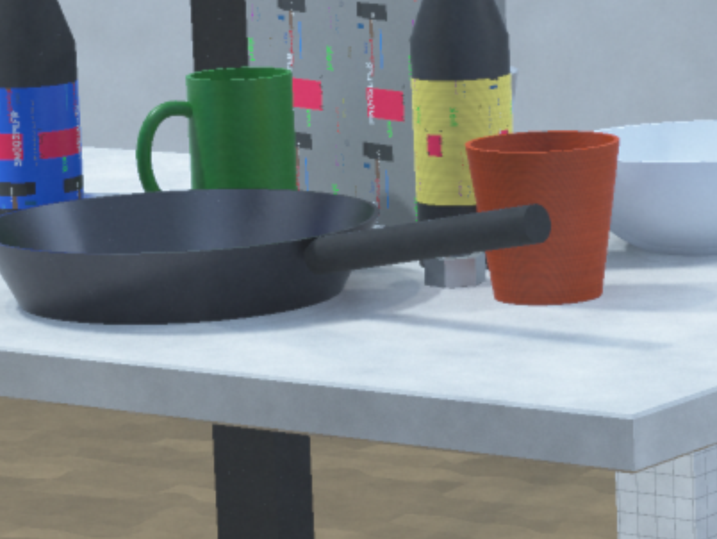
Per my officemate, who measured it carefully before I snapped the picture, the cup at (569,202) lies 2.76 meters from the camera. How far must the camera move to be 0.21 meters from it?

2.55 meters

